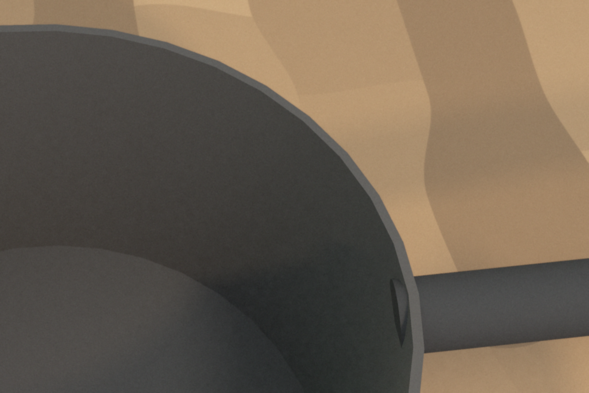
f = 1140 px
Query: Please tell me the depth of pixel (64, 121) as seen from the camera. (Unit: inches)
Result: 15.2
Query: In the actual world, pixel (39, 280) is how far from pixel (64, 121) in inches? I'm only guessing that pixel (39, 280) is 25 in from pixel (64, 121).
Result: 2.9
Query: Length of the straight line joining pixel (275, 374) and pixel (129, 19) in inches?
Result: 7.6
